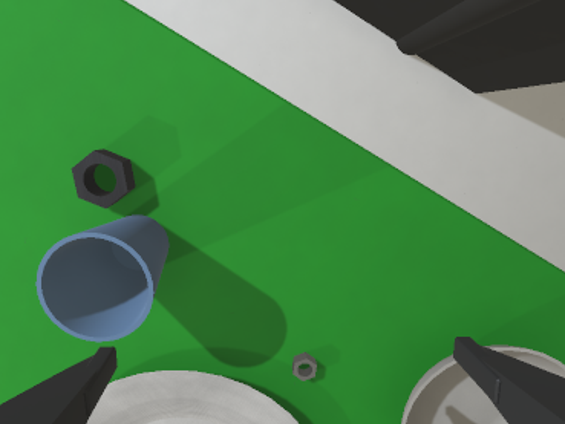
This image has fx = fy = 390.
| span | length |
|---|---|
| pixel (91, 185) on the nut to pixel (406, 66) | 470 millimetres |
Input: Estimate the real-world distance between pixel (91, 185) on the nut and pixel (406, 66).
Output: 470 millimetres
